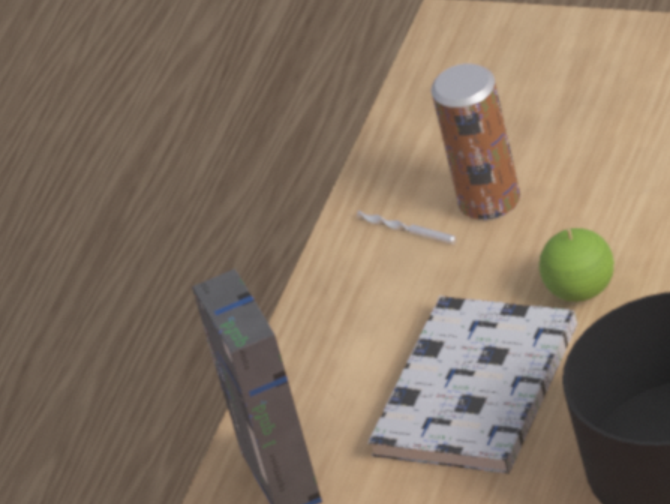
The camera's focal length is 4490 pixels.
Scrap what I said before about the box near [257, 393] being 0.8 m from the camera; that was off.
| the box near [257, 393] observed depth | 3.4 m |
